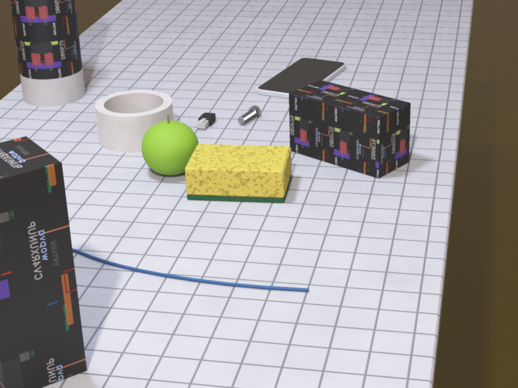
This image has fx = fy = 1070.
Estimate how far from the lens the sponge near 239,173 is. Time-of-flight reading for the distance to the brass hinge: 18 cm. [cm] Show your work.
Actual size ≈ 12.0 cm
Edges: (185, 172), (290, 174)
Apparent size = sqrt((290 - 185)^2 + (174 - 172)^2) = 105 px
Depth = focal length * actual size / apparent size = 1070 * 12.0 / 105 = 122.3 cm
